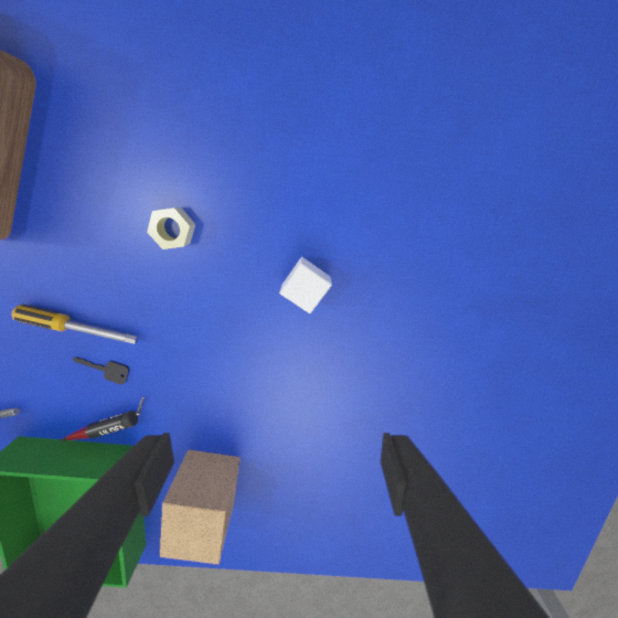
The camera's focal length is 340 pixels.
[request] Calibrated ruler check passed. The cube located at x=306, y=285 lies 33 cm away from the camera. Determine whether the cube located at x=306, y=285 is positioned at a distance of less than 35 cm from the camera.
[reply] Yes
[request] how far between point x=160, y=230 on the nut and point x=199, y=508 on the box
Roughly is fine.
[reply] About 29 cm
